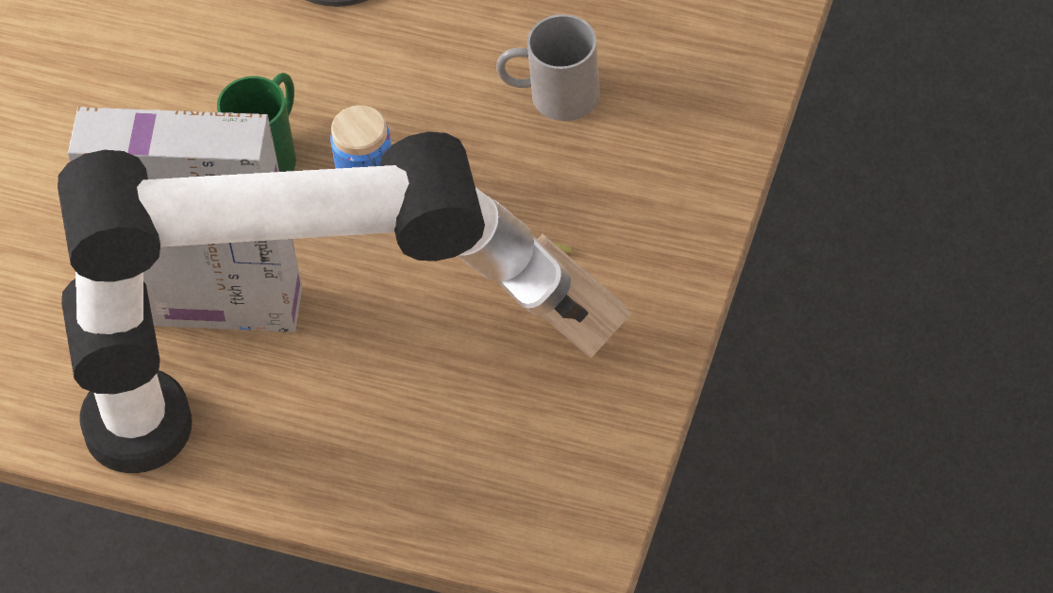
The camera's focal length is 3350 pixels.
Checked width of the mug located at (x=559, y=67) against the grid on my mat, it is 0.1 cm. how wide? It looks closer to 11 cm, so I'd double-check that 0.1 cm.
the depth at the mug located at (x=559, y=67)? 366 cm
